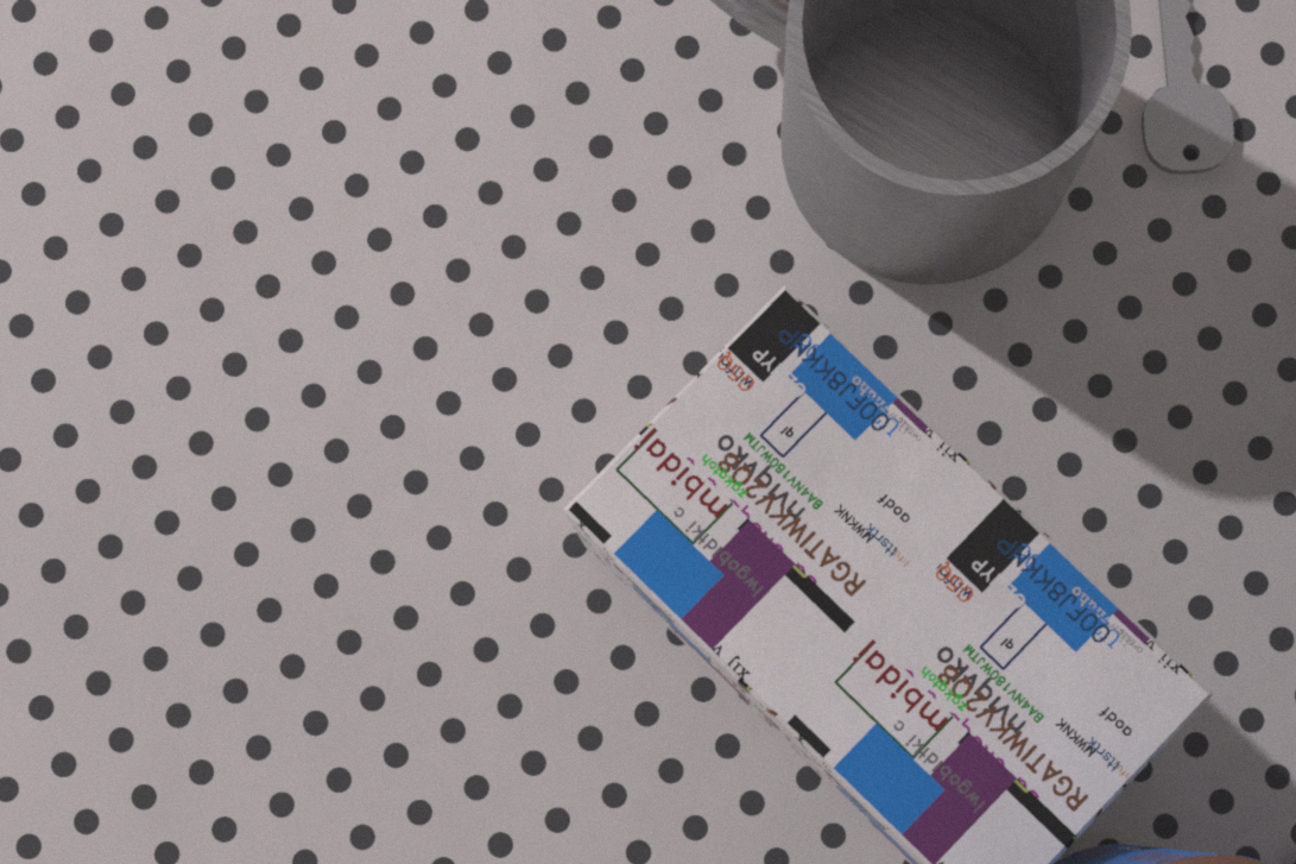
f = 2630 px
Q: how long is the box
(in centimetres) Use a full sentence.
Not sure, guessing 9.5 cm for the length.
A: The span of the box along its longest direction is 11.8 cm.
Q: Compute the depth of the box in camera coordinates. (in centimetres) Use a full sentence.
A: The depth of the box is 52.3 cm.
